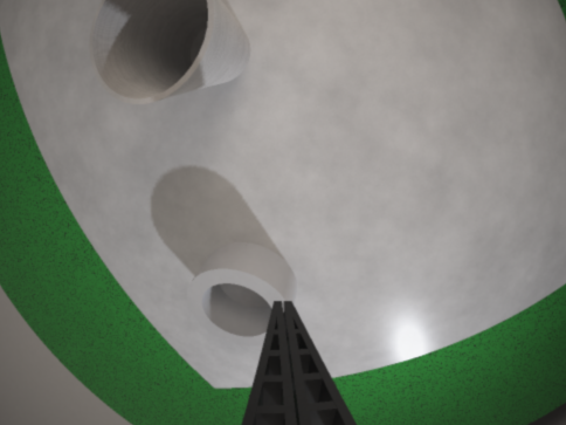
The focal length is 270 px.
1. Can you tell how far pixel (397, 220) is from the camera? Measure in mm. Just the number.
243
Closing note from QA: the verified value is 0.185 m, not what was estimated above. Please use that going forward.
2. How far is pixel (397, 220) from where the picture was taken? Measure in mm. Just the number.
185
